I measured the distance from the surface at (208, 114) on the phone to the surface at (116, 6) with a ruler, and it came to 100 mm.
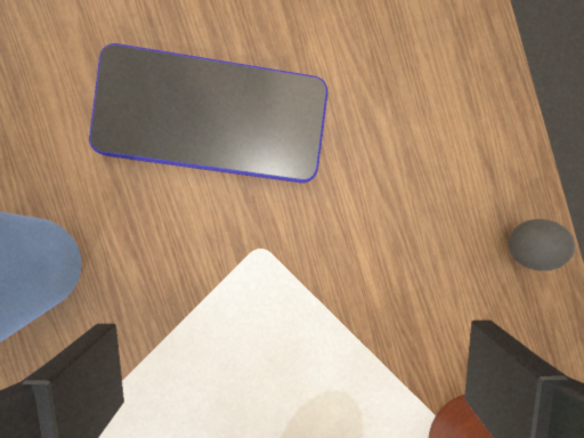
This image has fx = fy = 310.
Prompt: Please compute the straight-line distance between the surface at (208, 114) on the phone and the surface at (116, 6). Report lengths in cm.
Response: 10cm

